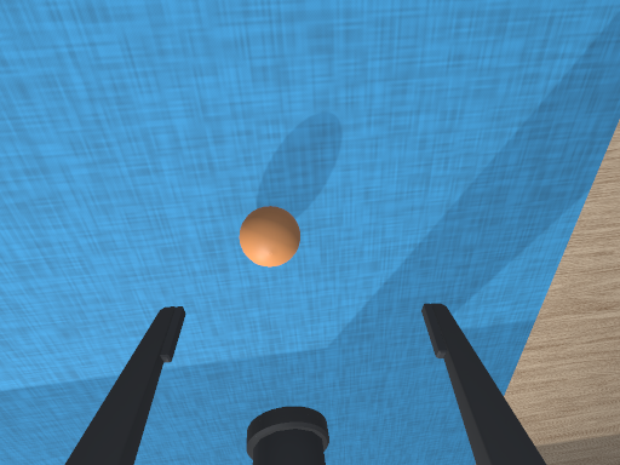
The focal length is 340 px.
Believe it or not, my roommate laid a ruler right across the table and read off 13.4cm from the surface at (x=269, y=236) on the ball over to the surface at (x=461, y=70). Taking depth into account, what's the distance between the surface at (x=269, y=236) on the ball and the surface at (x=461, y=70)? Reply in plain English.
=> Straight line: 13.4cm.
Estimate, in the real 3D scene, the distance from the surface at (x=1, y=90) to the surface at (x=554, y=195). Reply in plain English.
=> It comes to 31.8cm.
